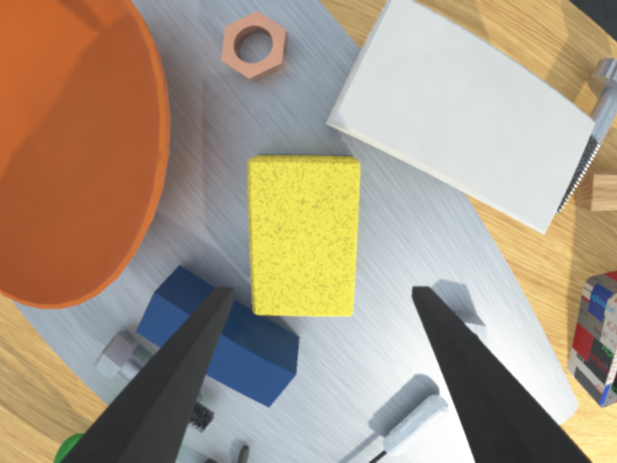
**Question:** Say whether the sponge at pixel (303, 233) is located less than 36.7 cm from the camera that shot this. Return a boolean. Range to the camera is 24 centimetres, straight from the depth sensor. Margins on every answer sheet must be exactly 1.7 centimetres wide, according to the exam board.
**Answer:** True.

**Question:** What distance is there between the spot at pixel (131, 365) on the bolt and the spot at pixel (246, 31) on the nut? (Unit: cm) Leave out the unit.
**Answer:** 27.9

